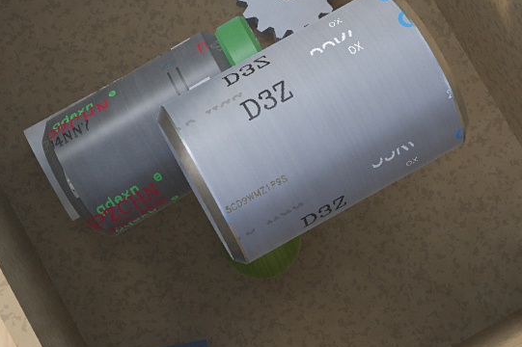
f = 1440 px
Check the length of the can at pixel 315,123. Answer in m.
0.111 m.
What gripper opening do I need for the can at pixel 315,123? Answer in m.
0.072 m.
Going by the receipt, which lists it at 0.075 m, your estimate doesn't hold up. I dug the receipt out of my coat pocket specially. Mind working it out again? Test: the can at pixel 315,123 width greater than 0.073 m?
Yes.
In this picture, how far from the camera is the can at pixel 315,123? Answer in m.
0.579 m.
